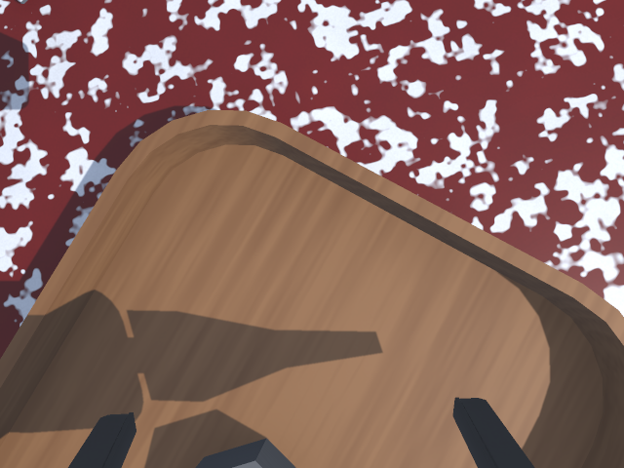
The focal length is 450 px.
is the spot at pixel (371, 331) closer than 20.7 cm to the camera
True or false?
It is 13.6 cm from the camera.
true

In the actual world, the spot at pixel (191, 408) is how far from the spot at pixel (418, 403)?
6.8 cm

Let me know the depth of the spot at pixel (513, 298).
13.4 cm from the camera.

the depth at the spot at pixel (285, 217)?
It's 14.2 cm away.

